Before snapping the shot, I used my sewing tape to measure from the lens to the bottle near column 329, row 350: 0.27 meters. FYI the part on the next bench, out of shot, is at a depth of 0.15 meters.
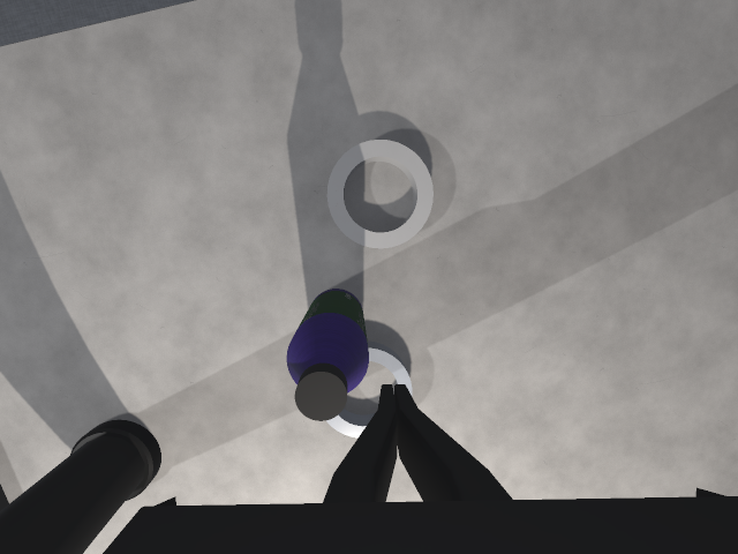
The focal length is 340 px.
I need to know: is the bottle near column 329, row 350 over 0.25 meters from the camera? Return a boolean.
True
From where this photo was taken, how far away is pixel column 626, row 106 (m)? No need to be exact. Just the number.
0.45
